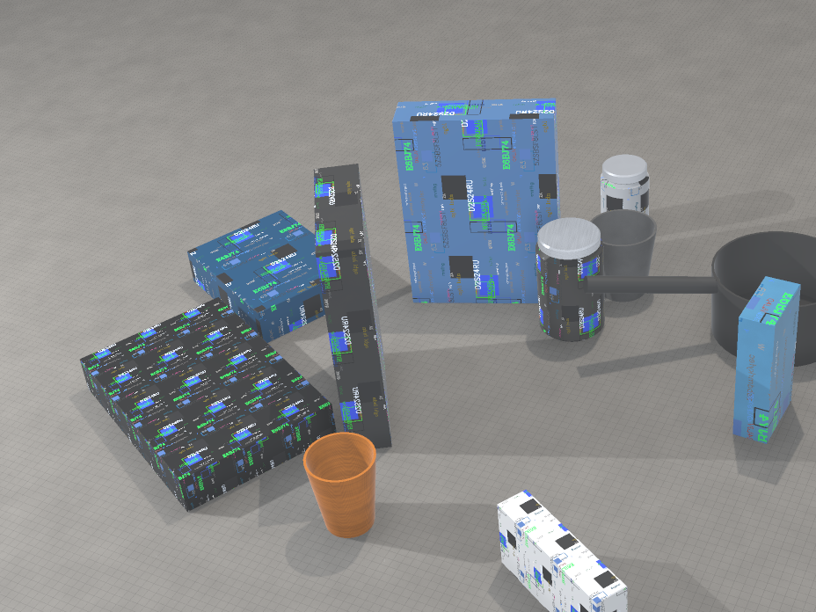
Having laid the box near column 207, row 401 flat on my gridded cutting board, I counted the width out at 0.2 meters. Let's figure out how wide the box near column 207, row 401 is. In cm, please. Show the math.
True size ≈ 20.0 cm, as given
Answer: 20.0 cm
